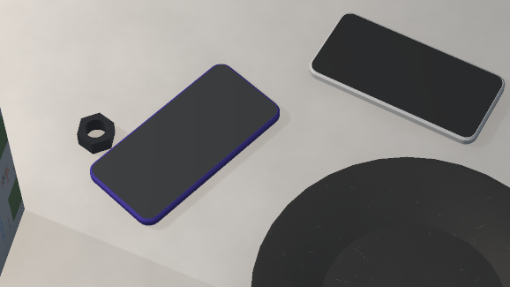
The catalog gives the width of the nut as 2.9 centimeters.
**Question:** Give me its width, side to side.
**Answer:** 2.9 centimeters

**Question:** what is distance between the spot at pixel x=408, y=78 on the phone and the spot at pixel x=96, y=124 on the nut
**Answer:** 24.7 centimeters

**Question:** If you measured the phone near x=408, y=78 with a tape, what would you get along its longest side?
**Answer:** 14.4 centimeters

